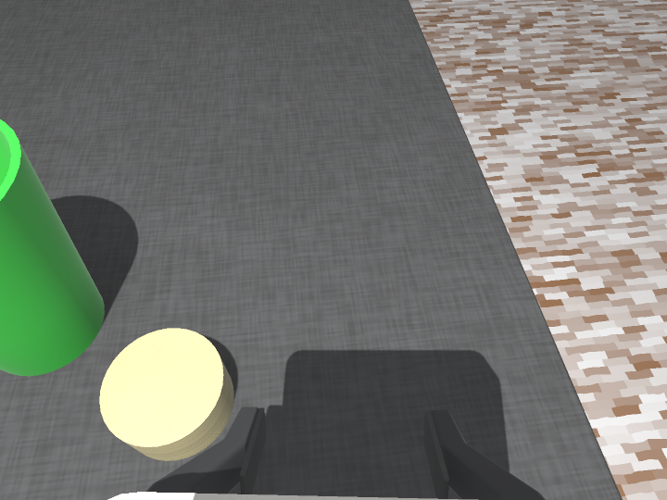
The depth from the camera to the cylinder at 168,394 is 175 mm.
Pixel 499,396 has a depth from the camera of 201 mm.
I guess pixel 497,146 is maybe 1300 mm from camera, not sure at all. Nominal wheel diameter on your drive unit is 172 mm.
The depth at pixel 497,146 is 1337 mm.
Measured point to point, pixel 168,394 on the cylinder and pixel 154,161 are 164 mm apart.
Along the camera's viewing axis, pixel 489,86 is 1508 mm out.
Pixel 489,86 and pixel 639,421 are 1082 mm apart.
